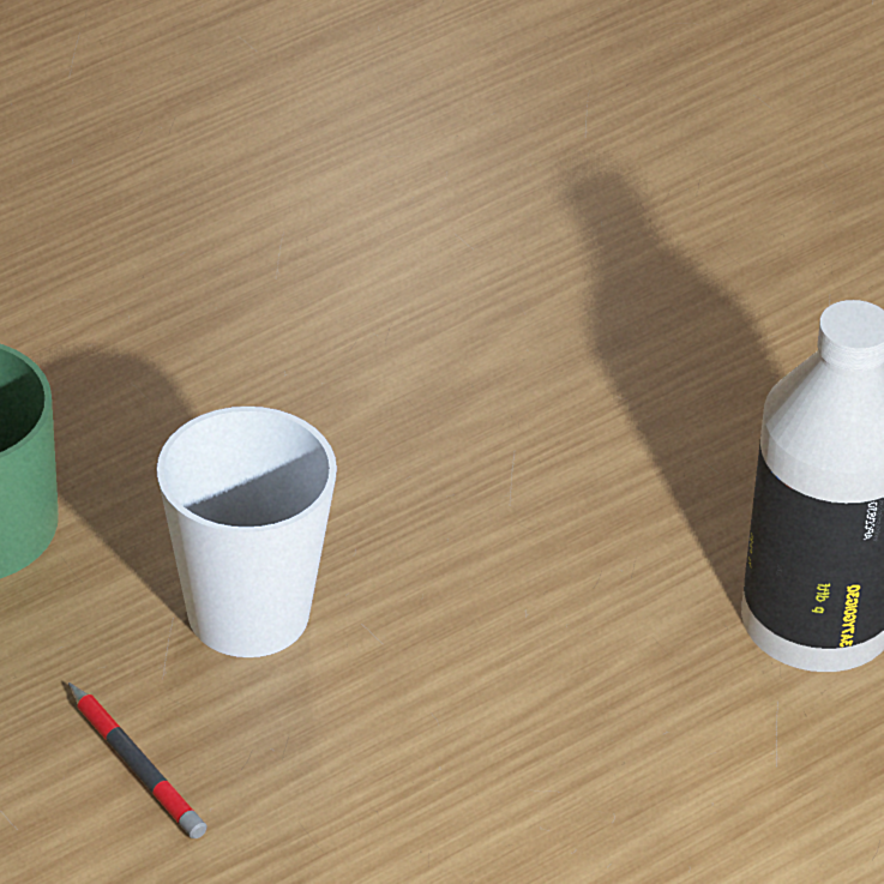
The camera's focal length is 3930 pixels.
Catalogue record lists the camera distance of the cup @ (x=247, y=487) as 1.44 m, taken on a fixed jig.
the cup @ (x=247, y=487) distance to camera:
1.44 m
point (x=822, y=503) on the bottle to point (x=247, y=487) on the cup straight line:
0.21 m
